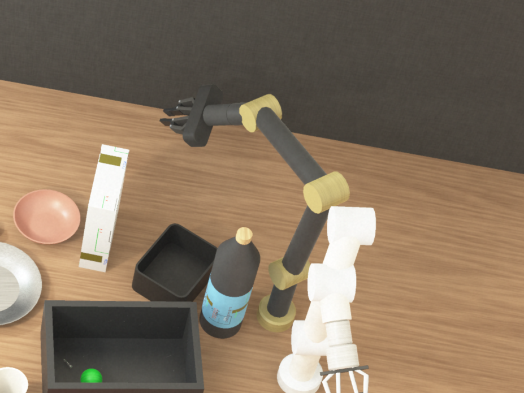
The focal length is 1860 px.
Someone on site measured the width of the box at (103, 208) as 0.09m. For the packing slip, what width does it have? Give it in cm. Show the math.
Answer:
Real size ≈ 9.0 cm (given)
So the width is 9.0 cm.
